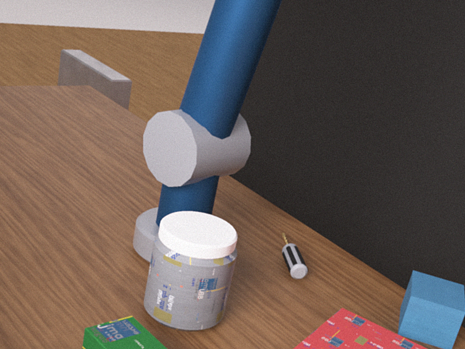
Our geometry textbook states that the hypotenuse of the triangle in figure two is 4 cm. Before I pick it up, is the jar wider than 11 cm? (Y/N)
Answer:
N.
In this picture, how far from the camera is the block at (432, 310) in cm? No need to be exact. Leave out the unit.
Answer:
78
